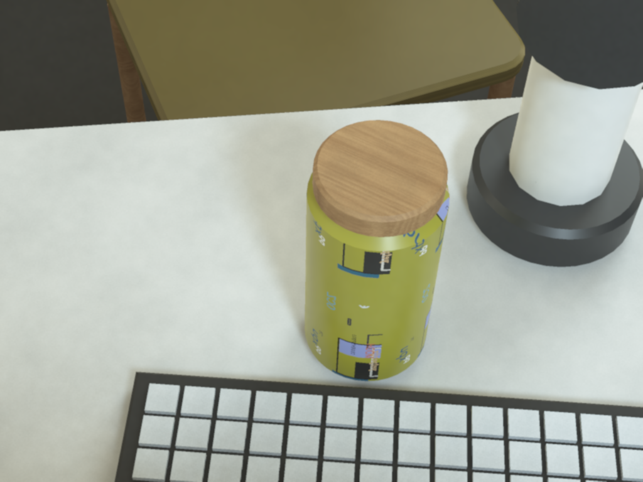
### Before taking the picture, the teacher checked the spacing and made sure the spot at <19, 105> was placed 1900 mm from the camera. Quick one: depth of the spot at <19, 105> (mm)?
1900 mm

